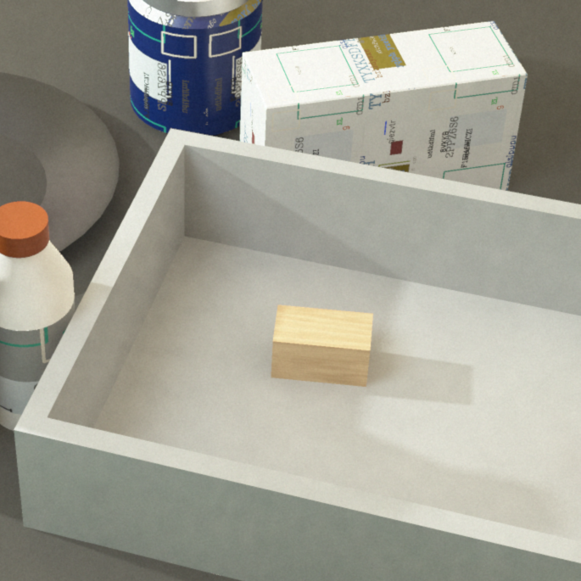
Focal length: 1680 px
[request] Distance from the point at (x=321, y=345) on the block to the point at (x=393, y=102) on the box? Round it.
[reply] 17 centimeters
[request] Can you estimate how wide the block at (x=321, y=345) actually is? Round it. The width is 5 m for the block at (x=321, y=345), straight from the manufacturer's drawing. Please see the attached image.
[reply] 5 m can't be right. It looks like about 5 centimeters.
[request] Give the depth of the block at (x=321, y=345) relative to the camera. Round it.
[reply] 94 centimeters
